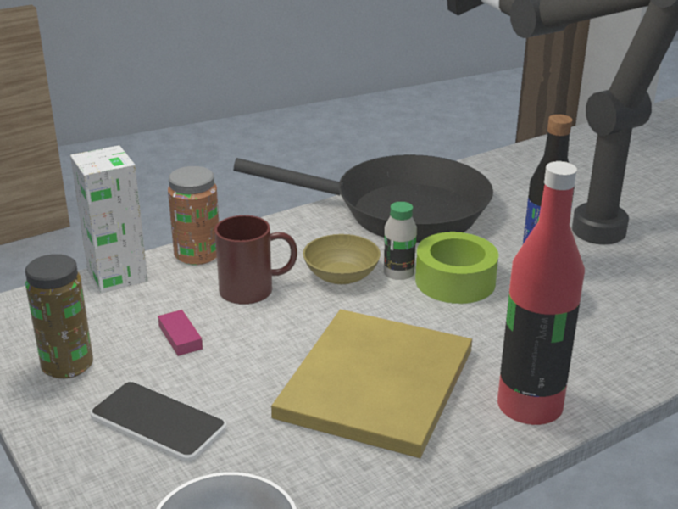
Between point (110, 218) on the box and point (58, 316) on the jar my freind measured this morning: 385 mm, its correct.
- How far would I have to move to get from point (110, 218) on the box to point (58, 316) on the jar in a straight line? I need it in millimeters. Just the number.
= 385
